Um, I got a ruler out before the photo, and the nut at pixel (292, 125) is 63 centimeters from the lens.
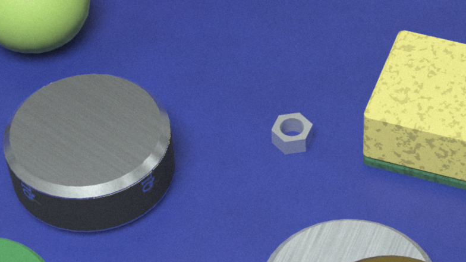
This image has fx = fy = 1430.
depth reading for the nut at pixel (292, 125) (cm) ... 63
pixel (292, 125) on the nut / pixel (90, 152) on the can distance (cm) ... 9.3
